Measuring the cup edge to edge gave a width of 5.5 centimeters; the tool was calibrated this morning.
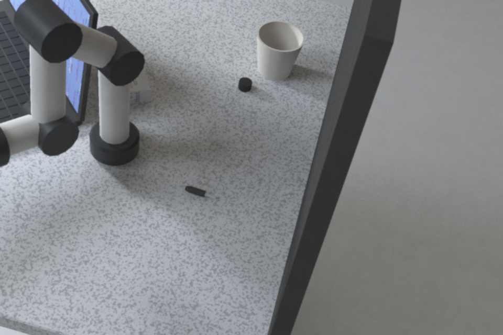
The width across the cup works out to 5.5 centimeters.
